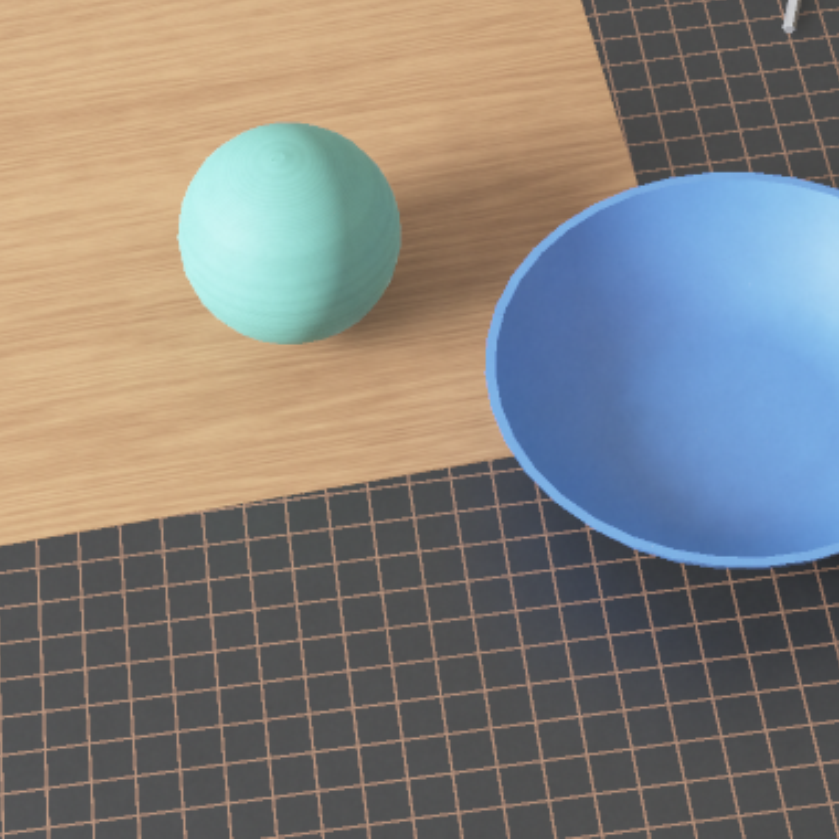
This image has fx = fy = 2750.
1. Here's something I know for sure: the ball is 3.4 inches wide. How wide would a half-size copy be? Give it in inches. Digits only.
1.7
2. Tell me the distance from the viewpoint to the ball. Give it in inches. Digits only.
41.8
